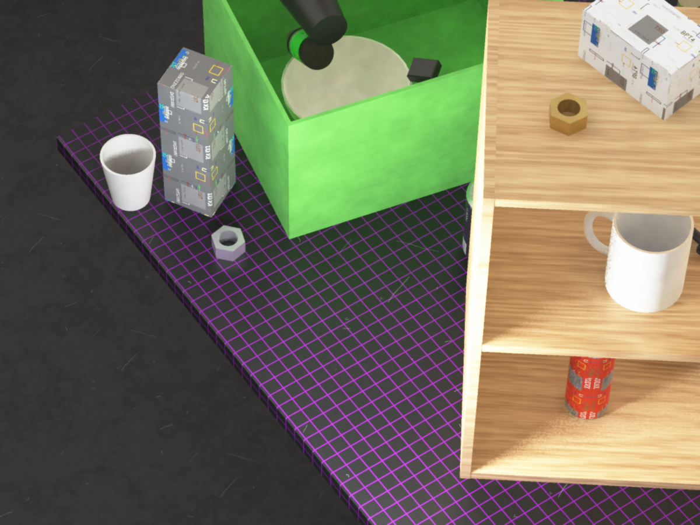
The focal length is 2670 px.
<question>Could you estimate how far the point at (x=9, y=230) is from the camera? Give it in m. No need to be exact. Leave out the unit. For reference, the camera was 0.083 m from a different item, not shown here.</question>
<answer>4.5</answer>
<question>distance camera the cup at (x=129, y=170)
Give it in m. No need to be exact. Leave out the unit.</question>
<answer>3.4</answer>
